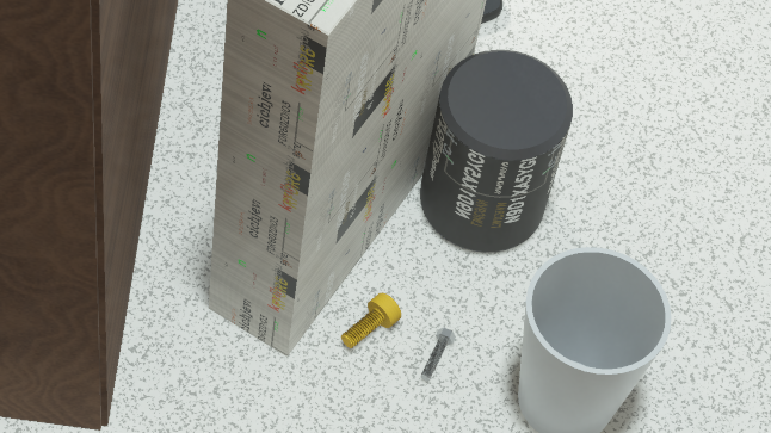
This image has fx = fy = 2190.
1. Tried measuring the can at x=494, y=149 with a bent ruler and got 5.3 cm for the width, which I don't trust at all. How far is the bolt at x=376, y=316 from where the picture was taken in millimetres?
1252
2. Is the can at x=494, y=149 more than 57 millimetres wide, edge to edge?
Yes
